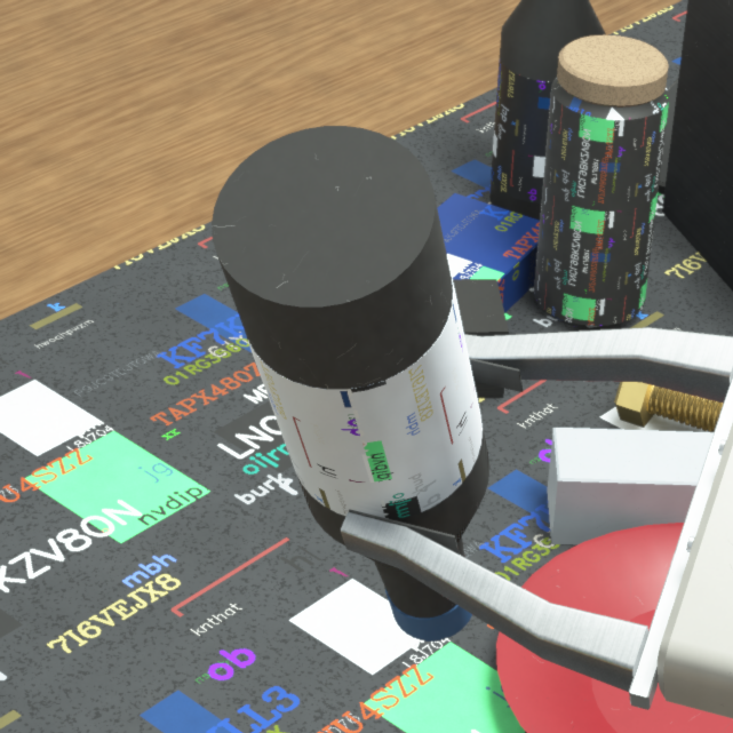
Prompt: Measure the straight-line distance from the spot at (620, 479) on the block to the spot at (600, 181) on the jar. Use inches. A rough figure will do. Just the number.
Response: 8

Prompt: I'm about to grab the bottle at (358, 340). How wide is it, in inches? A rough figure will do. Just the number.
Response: 2

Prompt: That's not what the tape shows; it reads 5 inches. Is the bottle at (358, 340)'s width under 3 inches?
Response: No

